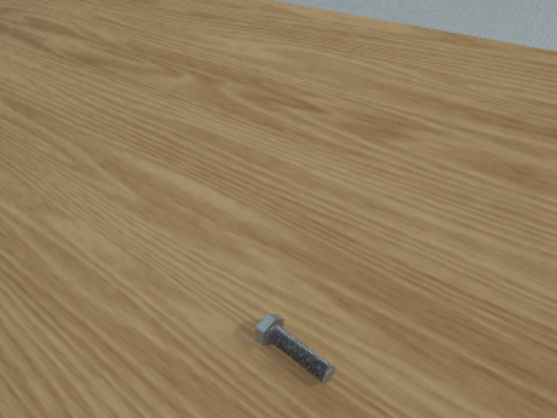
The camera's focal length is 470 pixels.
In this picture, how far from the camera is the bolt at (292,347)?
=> Approximately 140 millimetres.
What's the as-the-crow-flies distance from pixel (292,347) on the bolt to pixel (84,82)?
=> Approximately 214 millimetres.
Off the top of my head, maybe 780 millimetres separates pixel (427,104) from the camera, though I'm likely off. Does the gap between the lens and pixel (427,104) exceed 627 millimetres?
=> No.
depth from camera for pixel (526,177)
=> Approximately 166 millimetres.
